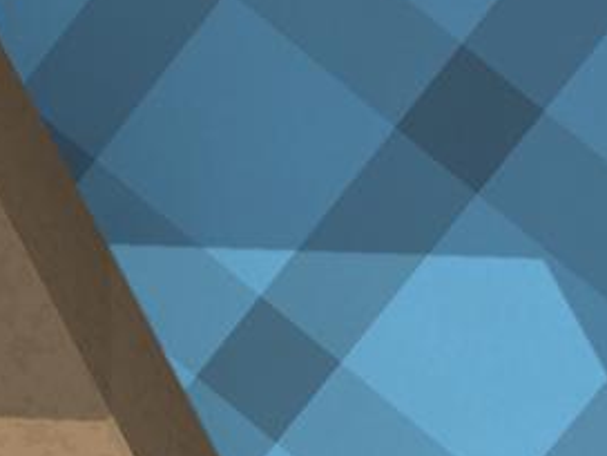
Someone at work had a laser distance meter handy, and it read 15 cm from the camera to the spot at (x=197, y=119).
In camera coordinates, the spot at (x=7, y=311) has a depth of 13 cm.
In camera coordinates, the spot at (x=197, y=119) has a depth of 15 cm.
